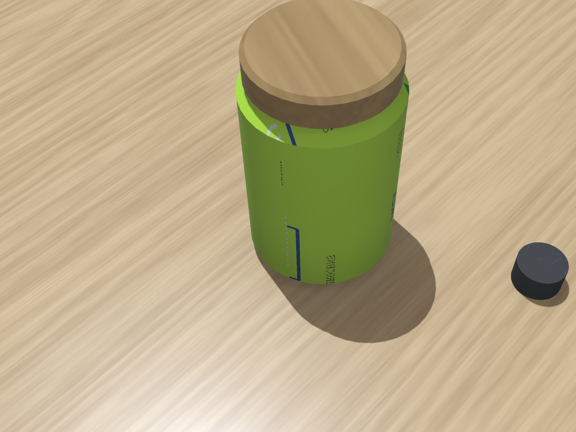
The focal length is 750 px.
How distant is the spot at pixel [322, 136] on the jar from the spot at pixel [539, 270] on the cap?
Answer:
~4.9 in
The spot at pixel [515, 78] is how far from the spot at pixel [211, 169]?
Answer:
~7.1 in
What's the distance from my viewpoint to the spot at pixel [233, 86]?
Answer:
~16.8 in
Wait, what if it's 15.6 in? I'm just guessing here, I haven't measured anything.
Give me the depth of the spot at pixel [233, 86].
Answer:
~16.8 in
